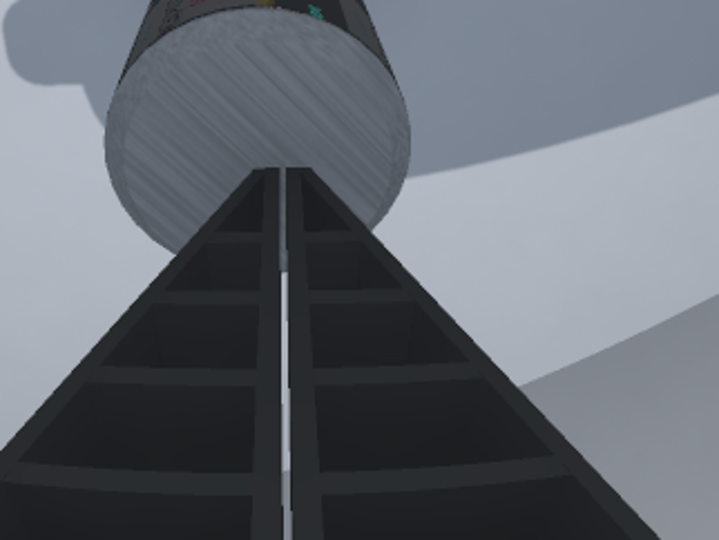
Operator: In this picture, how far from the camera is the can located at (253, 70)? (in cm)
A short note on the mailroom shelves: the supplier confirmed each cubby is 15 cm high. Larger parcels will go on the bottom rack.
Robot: 10.6 cm.
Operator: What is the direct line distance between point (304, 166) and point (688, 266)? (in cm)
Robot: 28.5 cm.
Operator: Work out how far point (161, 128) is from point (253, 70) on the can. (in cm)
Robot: 1.8 cm.
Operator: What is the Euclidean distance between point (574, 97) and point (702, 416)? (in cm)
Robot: 29.4 cm.
